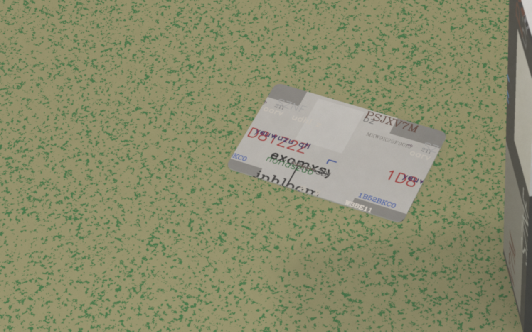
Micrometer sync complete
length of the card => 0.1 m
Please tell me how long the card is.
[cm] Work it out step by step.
True size ≈ 10.0 cm (from the question)
No estimate is needed, so the answer is 10.0 cm.
